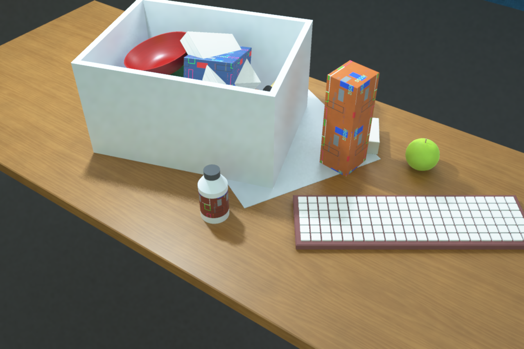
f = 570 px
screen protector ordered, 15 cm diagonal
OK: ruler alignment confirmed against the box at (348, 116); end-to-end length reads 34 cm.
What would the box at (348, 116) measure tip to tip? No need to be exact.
34 cm
